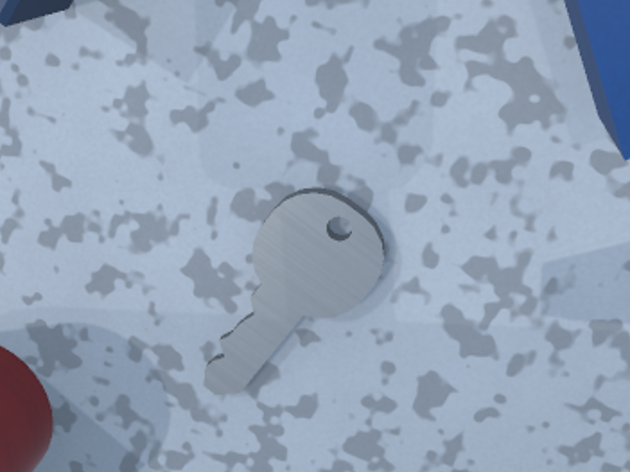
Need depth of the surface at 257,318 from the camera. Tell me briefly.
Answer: I'd say 16.4 cm.
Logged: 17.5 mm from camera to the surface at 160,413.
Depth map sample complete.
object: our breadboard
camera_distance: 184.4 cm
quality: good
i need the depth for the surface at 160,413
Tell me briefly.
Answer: It looks closer to 17.5 cm, so I'd double-check that 17.5 mm.
